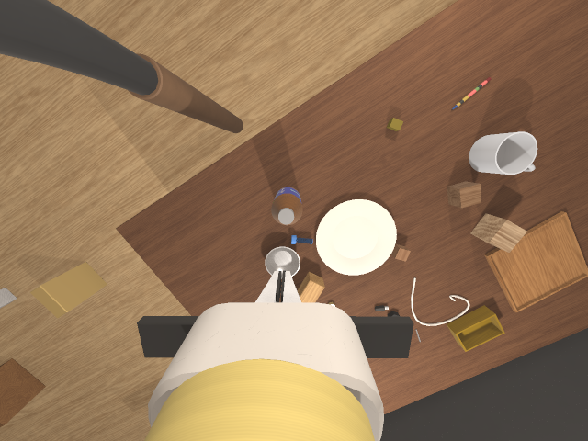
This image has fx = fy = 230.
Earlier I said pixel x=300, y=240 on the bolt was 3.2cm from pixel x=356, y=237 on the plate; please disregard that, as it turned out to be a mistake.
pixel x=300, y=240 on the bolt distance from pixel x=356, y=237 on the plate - 15.2cm
